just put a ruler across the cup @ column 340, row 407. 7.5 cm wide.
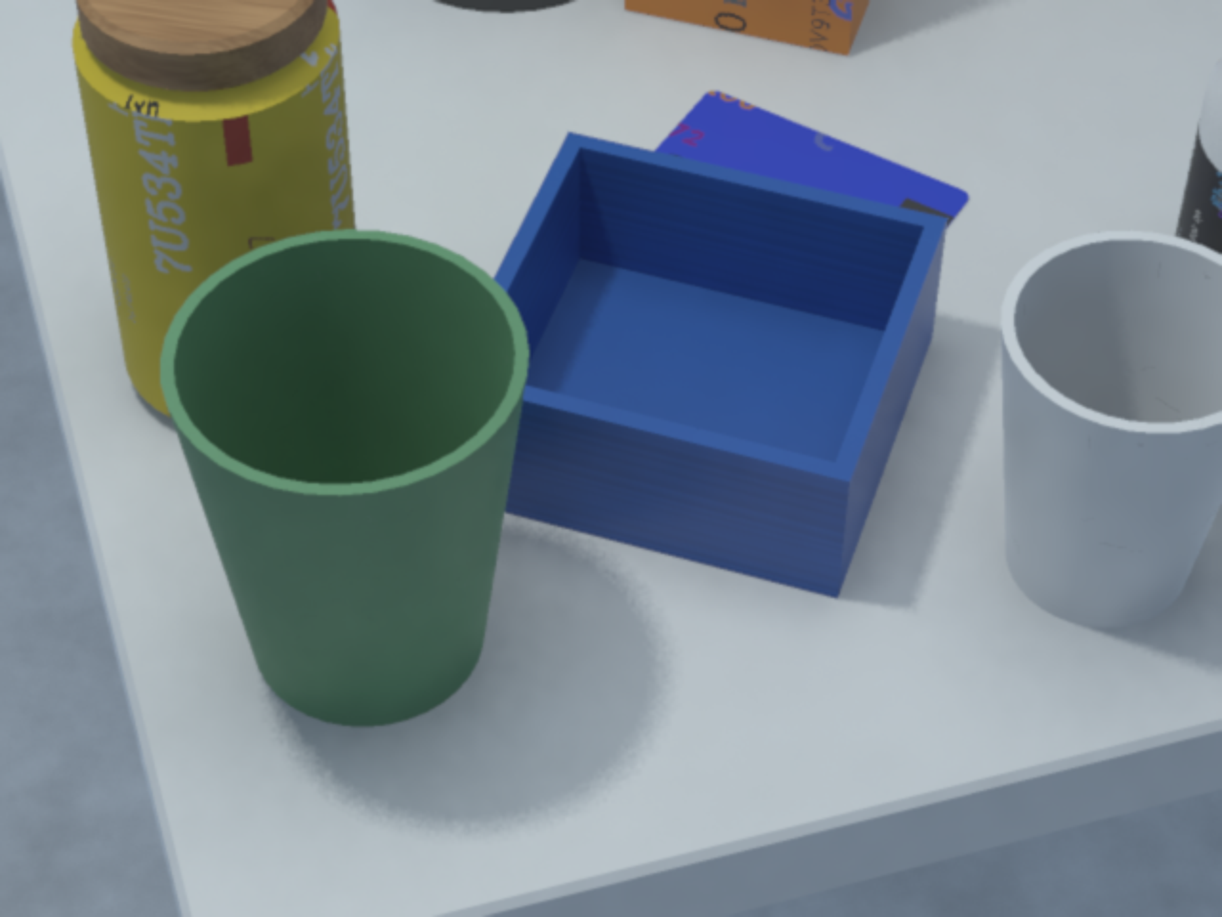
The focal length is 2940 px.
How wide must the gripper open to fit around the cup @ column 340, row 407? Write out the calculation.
Physical size = 7.5 cm (from the question)
Answer: 7.5 cm
